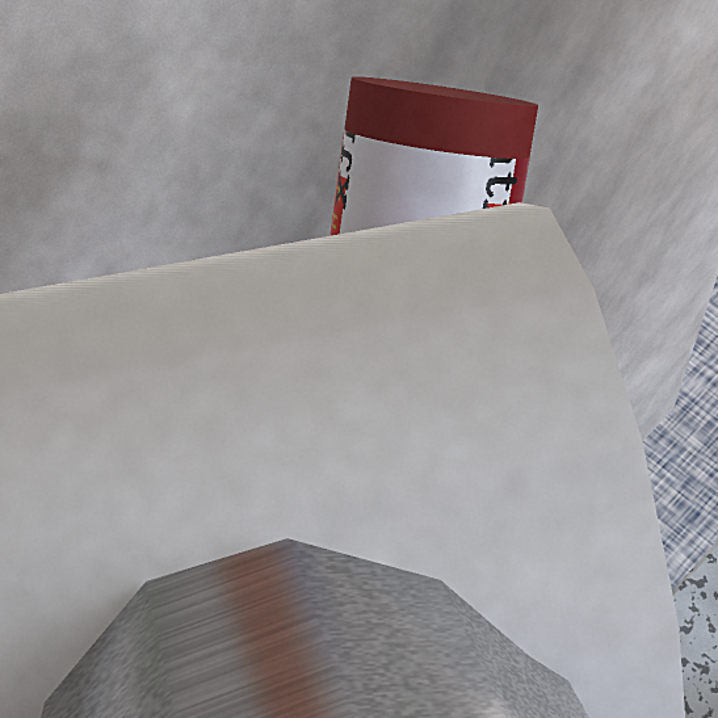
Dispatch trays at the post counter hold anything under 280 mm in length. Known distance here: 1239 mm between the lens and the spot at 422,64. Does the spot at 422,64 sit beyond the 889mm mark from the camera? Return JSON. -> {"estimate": true}
